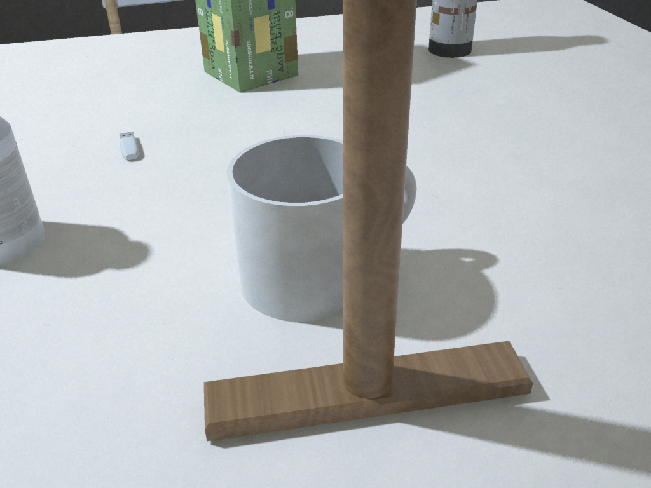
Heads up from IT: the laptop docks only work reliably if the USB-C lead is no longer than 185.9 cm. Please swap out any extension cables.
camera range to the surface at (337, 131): 57.4 cm.
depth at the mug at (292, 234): 33.9 cm.
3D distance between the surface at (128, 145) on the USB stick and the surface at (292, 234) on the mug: 26.2 cm.
